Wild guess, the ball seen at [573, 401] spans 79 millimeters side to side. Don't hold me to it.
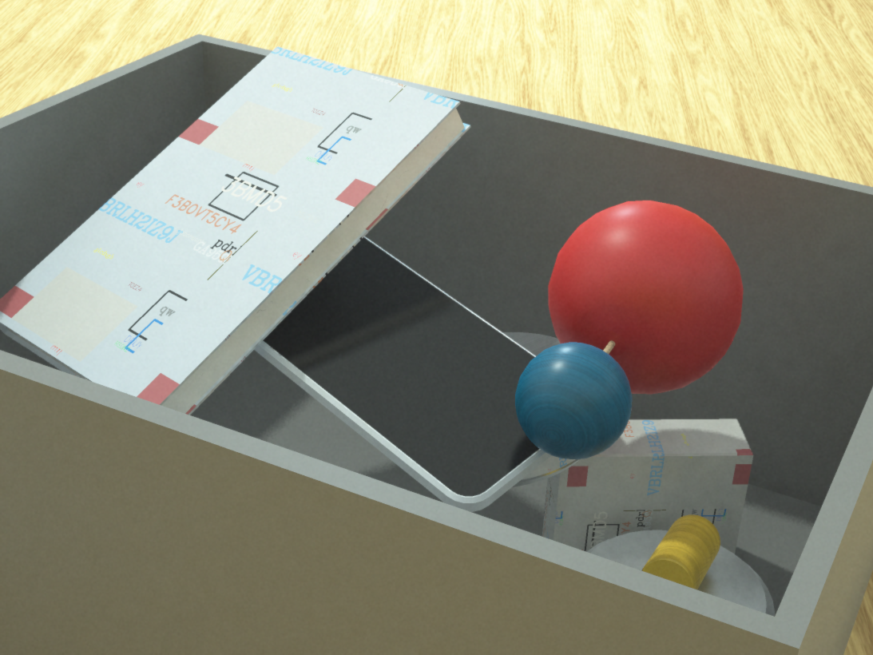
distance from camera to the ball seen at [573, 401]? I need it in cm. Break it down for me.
Physical size ≈ 4.2 cm
Edges: (532, 359), (614, 442)
Size in pixels = √((614 - 532)² + (442 - 359)²) = 117 px
Focal length ≈ 1330 px
Distance = focal length · physical size / size in pixels = 1330 · 4.2 / 117 = 47.7 cm
